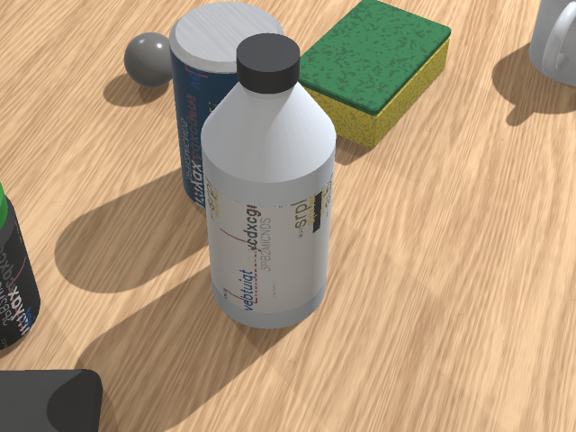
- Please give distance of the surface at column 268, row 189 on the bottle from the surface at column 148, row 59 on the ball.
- approximately 9.5 in
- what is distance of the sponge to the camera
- approximately 25.3 in
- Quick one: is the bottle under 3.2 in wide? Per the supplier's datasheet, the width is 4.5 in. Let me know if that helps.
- no
